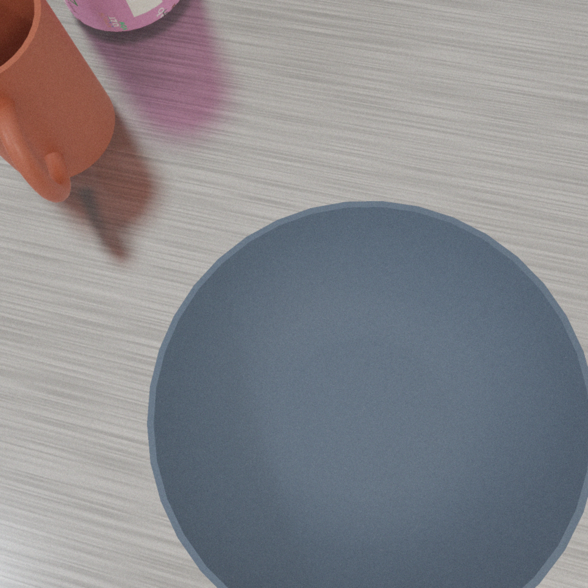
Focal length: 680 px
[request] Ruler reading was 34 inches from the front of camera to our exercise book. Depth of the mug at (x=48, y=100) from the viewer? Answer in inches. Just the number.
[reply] 13.1
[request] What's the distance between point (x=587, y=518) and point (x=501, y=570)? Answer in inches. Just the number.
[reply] 2.4
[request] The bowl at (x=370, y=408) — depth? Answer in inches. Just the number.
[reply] 13.3
